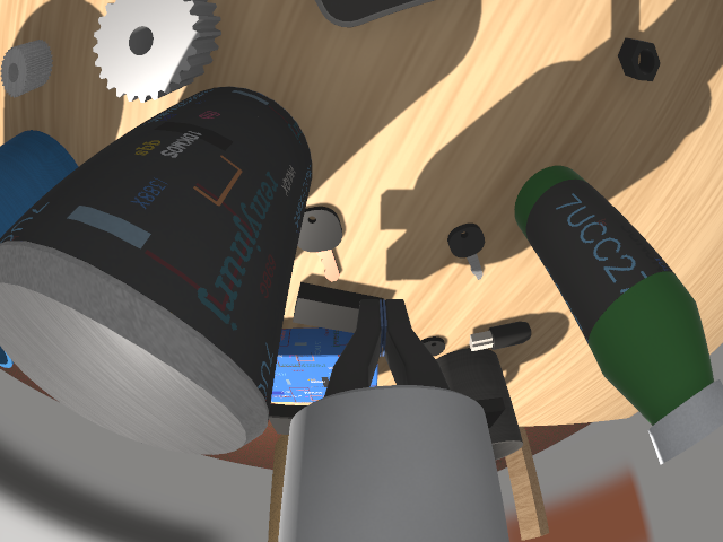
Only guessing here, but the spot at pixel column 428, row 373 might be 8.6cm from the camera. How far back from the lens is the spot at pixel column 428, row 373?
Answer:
about 11.9cm
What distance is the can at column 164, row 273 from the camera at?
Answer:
about 3.9cm
